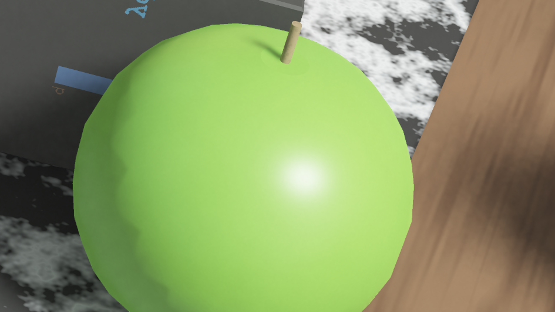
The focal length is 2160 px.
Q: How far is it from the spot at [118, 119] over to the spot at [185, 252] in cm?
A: 3.6 cm.
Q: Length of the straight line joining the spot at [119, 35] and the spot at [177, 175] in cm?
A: 7.8 cm.
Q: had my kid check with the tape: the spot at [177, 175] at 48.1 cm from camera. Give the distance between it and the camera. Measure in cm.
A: 48.1 cm.
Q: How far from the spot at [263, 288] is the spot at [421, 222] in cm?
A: 12 cm.
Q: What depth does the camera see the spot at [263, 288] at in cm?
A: 48.5 cm.
